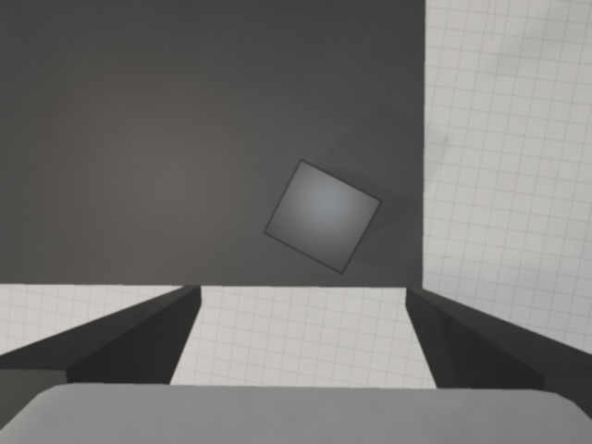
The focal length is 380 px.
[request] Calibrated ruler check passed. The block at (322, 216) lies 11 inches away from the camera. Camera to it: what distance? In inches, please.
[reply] 11 inches
